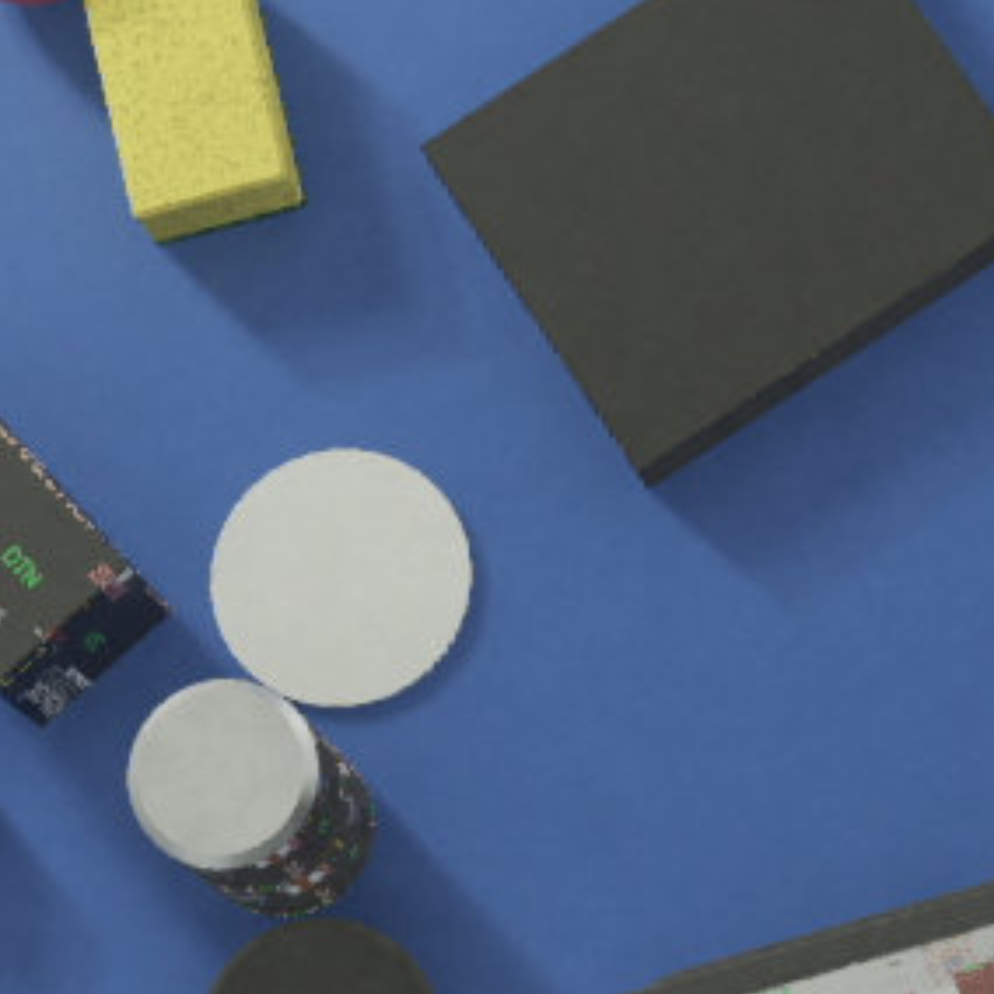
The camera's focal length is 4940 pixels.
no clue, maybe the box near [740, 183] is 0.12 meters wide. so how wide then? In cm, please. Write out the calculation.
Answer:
Depth ≈ 180.9 cm
Edge pixels: (534, 318), (943, 48)
Size in pixels = √((943 − 534)² + (318 − 48)²) = 490 px
Physical size = depth × size in pixels ÷ focal length = 180.9 × 490 ÷ 4940 = 17.9 cm
